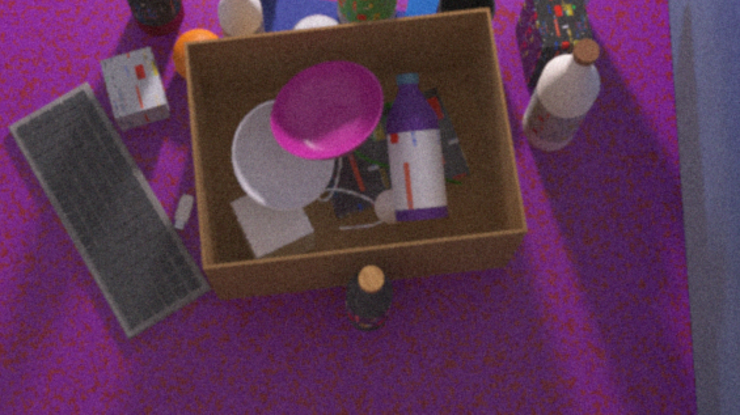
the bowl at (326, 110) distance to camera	1.68 m
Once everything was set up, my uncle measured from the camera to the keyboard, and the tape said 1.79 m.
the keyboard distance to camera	1.79 m
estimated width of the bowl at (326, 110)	0.14 m
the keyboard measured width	0.13 m
